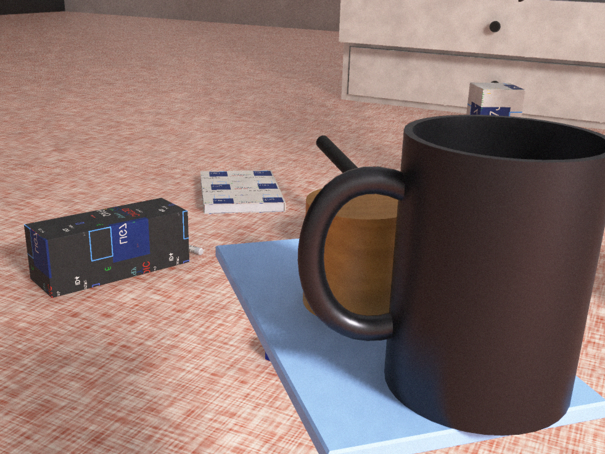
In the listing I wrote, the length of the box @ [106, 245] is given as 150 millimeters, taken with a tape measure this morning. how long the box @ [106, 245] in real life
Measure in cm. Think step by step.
True size = 15.0 cm, as given
No estimate is needed, so the answer is 15.0 cm.
